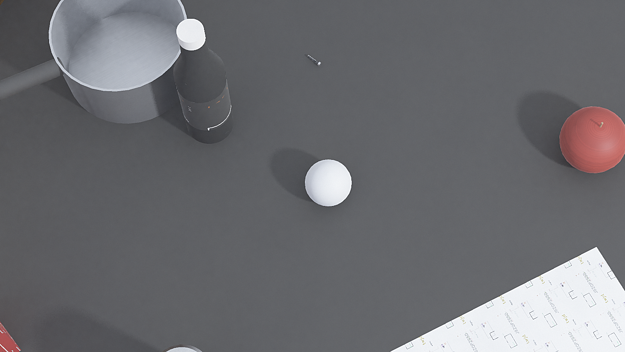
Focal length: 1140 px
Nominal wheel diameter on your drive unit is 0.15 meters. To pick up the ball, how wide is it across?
0.06 meters.

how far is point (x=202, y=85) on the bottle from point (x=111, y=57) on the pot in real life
0.23 meters.

